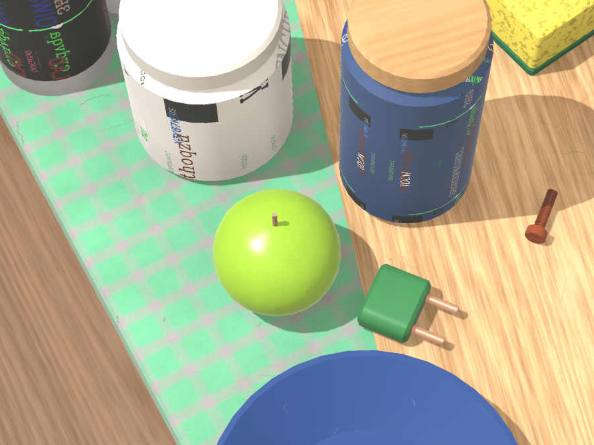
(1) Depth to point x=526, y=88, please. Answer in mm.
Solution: 768 millimeters from the camera.
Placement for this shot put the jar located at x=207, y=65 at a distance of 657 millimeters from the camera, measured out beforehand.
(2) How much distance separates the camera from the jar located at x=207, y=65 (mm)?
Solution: 657 millimeters.
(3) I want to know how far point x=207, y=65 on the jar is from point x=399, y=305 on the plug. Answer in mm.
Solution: It comes to 154 millimeters.
